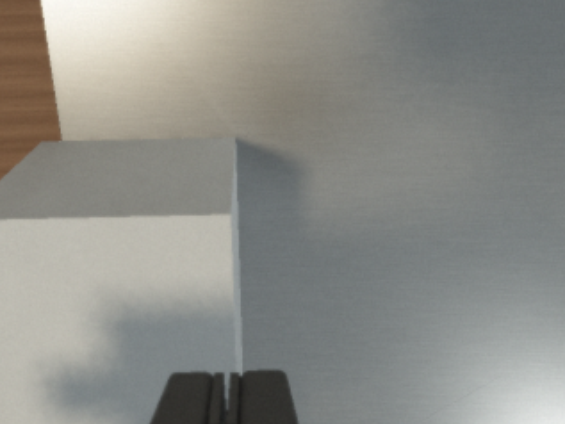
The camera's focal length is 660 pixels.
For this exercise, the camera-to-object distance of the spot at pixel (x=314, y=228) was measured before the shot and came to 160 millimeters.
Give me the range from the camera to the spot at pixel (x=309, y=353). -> 173 millimeters.
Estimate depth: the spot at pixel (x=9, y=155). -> The camera is 149 millimeters from the spot at pixel (x=9, y=155).
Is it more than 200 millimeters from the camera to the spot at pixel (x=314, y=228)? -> nope
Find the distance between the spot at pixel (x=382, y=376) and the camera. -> The camera is 177 millimeters from the spot at pixel (x=382, y=376).
